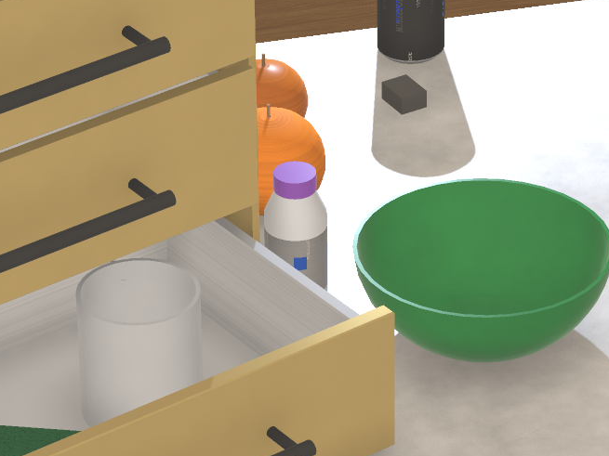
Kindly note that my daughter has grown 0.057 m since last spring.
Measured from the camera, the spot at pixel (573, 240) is 2.8 m away.
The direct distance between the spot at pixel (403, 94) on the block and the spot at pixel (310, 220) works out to 0.3 m.
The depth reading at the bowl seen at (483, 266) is 2.8 m.
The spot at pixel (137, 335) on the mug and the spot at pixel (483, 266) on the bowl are 0.3 m apart.
